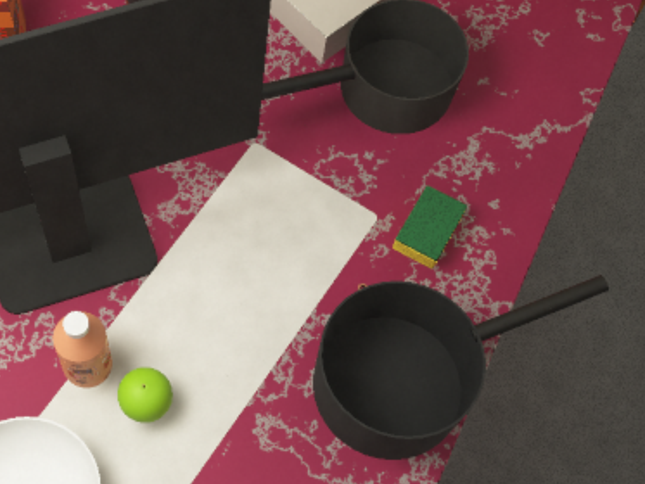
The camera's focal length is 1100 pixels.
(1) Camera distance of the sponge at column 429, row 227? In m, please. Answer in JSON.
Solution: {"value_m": 1.49}
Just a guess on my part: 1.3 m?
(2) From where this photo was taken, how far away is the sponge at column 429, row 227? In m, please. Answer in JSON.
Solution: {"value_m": 1.49}
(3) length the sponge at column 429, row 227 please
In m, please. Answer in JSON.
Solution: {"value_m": 0.1}
